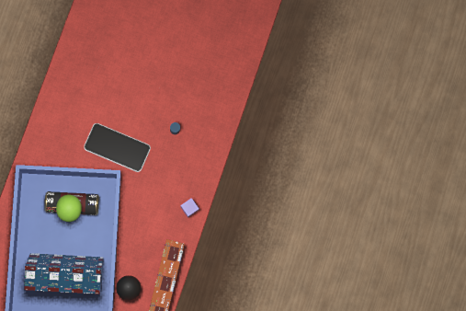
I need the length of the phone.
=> close to 0.16 meters
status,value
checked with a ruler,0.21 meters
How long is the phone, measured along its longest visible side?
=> 0.21 meters end to end.
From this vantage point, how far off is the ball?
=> 4.37 meters from the camera.
